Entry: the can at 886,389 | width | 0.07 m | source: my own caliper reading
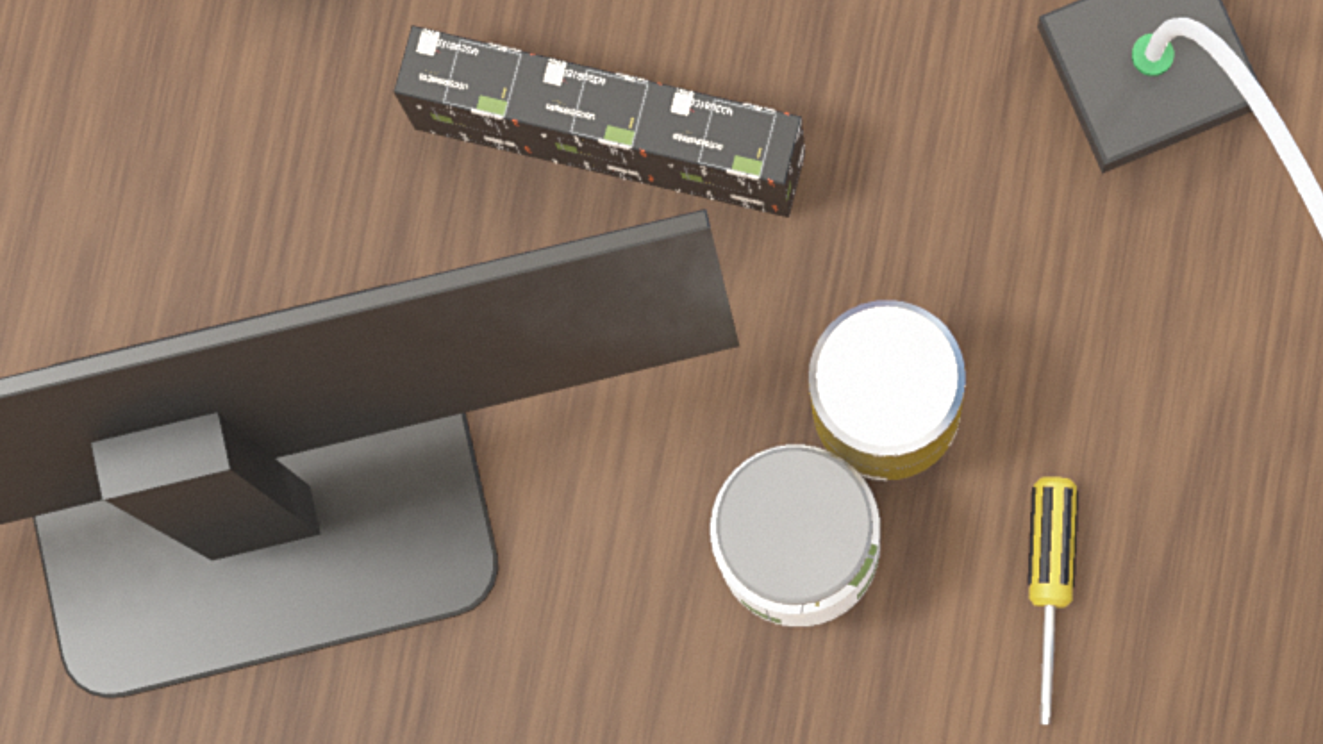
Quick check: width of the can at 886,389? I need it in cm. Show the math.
True size = 7.0 cm (given)
There's nothing to calculate: the width is 7.0 cm.
